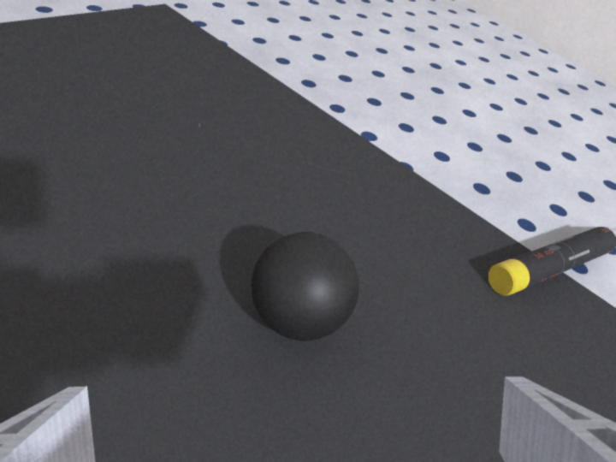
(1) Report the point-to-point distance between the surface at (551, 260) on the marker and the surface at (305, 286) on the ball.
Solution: about 16.8 centimetres
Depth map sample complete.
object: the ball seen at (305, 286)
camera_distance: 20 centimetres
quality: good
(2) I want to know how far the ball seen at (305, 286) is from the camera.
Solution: 20 centimetres
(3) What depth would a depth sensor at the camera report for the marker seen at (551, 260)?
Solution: about 28.8 centimetres
